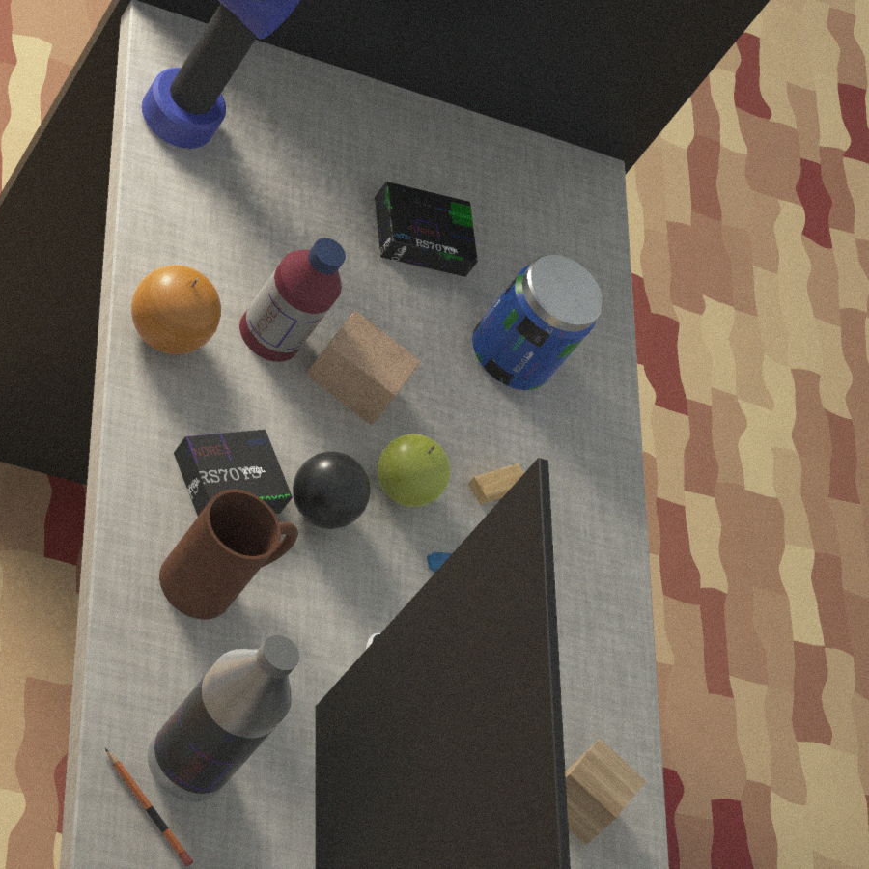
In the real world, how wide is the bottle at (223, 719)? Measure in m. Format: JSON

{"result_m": 0.07}

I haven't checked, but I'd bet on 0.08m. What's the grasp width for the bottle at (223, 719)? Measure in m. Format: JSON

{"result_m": 0.07}

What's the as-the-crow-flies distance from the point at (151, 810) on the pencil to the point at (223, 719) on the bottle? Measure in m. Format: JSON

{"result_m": 0.12}

